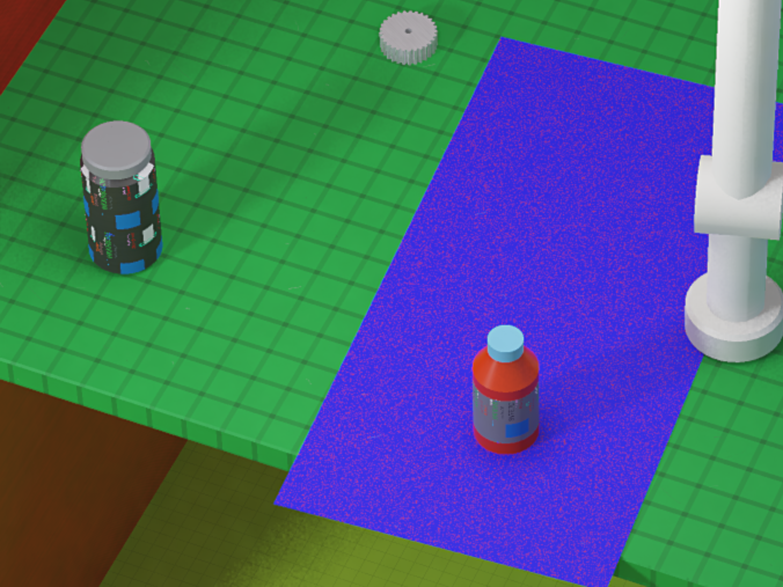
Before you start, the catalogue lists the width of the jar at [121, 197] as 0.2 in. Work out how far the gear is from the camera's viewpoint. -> It's roughly 13.9 ft from the lens.
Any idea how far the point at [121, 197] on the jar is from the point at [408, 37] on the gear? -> roughly 1.2 ft
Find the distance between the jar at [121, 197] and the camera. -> Estimated at 13.1 ft.
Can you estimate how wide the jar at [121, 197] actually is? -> 0.2 in can't be right. It looks like about 0.2 ft.
